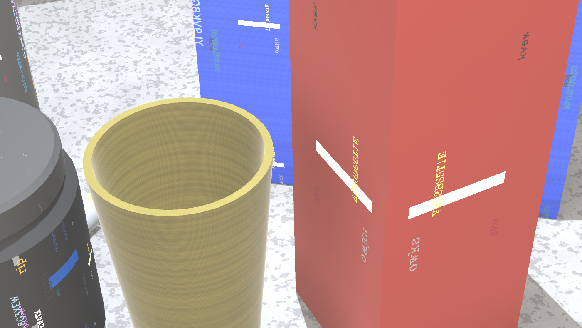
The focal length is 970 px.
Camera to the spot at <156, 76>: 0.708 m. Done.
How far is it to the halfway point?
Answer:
0.354 m
